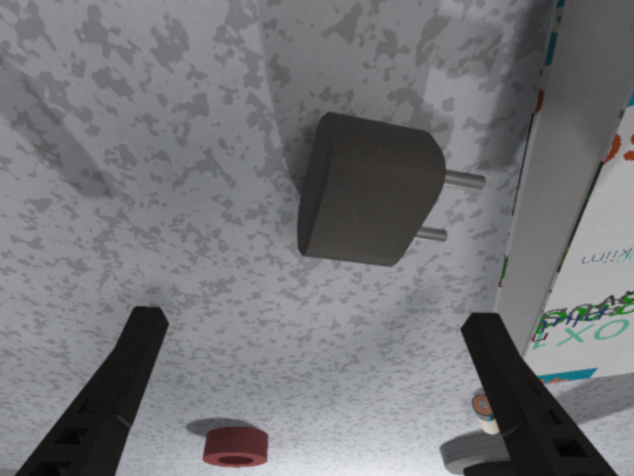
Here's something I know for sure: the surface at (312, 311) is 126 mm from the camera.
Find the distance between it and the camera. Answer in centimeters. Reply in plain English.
The depth of the surface at (312, 311) is 12.6 centimeters.
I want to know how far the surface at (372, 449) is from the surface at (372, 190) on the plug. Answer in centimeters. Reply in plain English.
Straight-line distance, the surface at (372, 190) on the plug to the surface at (372, 449): 30.2 centimeters.
